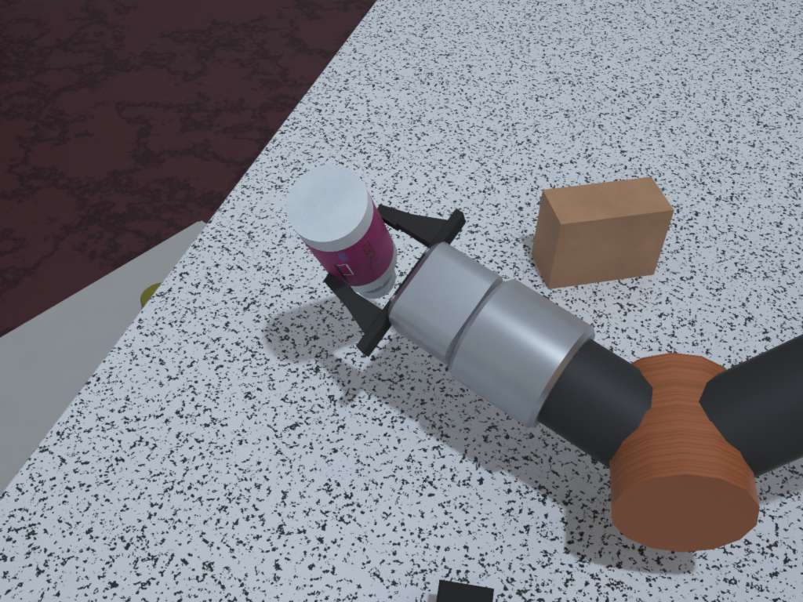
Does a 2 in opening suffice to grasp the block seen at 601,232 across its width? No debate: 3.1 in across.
no

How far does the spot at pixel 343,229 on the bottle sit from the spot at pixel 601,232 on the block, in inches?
roughly 7.4 in

